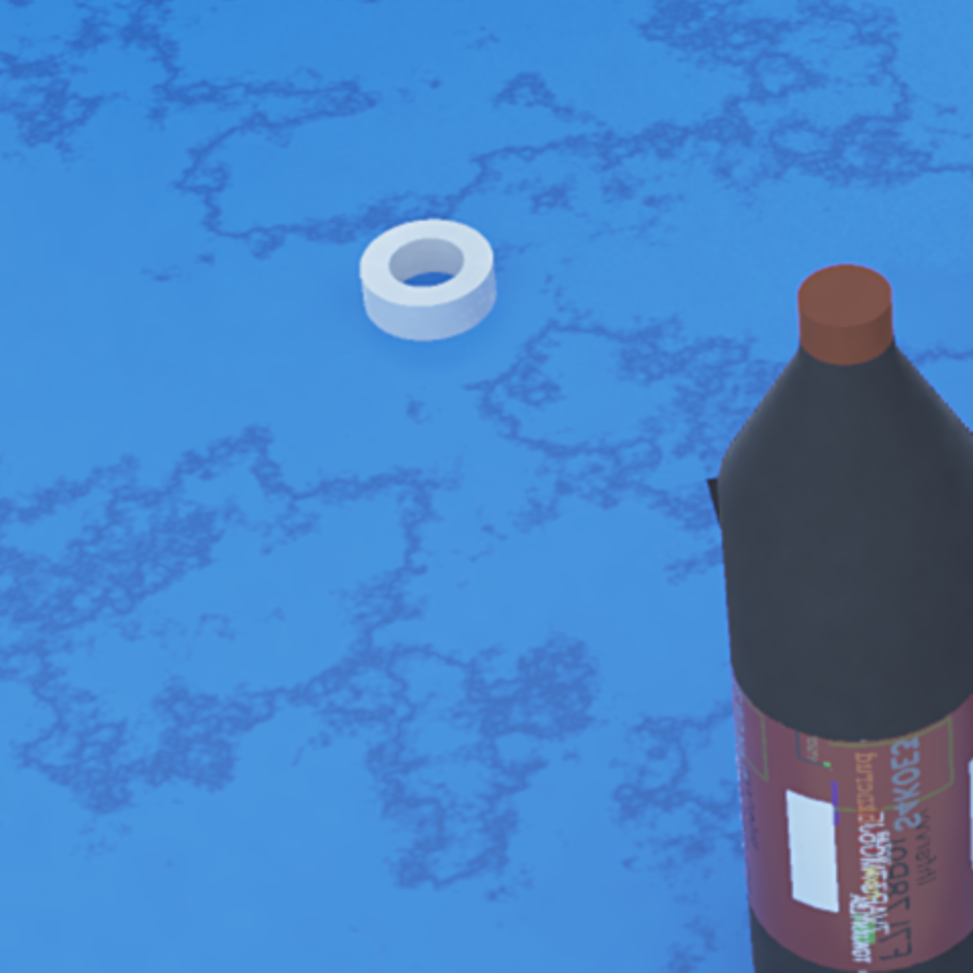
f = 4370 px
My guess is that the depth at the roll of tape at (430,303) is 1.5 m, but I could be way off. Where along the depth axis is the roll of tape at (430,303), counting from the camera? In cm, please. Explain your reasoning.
True size ~ 5.5 cm
Opposite edges: (362, 280), (493, 280)
Apparent size = 493 - 362 = 131 px
Depth = focal length * true size / apparent size = 4370 * 5.5 / 131 = 183.5 cm
